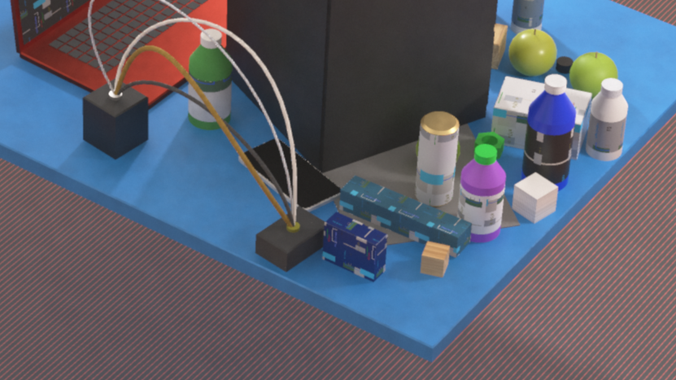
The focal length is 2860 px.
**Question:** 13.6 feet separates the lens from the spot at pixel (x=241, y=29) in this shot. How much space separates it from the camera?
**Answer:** 13.6 feet

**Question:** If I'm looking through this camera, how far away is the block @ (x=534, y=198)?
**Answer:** 13 feet

